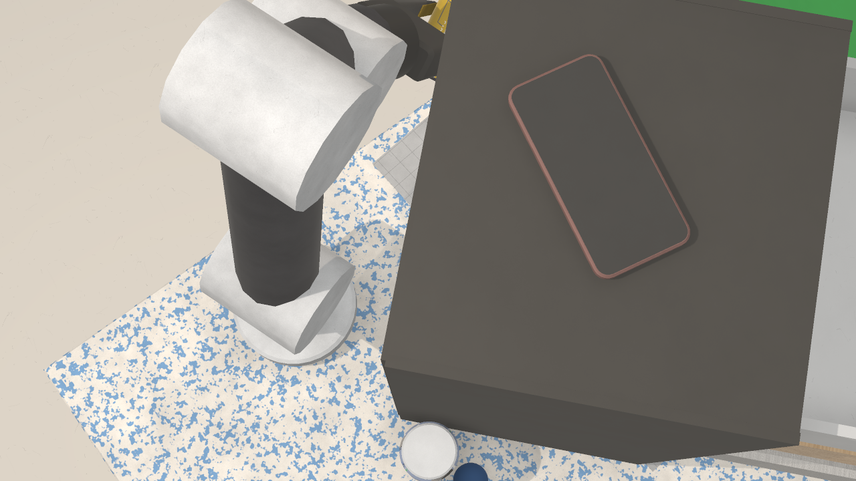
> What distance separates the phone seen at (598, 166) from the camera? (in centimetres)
83.8 centimetres
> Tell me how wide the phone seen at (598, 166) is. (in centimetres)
7.2 centimetres
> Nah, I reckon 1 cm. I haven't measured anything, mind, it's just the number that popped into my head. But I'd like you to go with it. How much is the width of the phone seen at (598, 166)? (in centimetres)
7.2 centimetres
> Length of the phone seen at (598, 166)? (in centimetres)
14.9 centimetres
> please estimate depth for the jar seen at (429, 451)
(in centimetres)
126.6 centimetres
